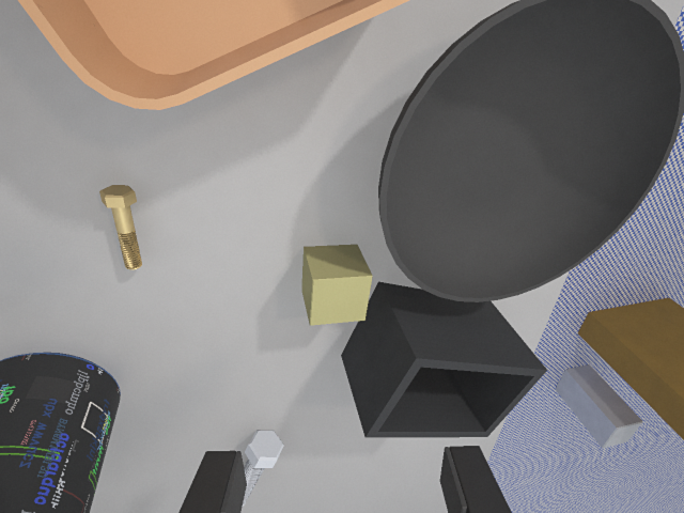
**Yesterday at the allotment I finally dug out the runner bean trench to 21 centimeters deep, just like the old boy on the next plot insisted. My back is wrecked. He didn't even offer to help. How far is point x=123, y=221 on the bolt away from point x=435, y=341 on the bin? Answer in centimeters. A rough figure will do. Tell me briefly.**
Looks like 17 centimeters.

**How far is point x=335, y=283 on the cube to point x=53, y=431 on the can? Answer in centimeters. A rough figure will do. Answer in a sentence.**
The distance is about 15 centimeters.

